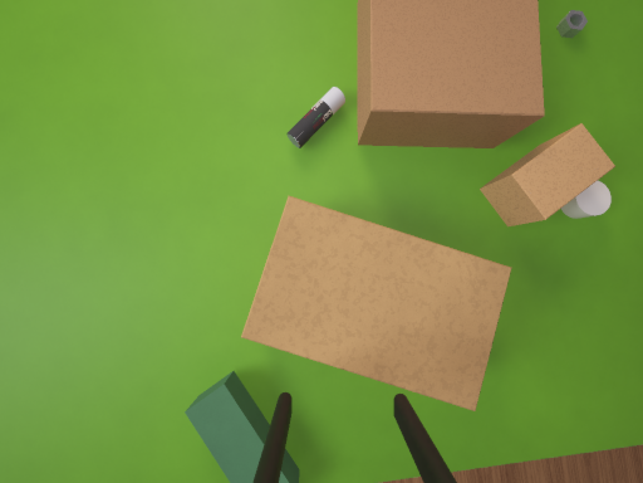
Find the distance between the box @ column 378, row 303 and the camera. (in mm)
around 153 millimetres

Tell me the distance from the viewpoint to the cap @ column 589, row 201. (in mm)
around 203 millimetres

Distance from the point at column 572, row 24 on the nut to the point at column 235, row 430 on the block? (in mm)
around 389 millimetres

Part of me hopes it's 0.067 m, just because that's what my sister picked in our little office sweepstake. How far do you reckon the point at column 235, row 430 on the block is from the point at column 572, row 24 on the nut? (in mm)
around 389 millimetres

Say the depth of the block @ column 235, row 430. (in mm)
around 173 millimetres

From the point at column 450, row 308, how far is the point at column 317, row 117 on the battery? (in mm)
around 155 millimetres

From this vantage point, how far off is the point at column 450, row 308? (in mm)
around 154 millimetres

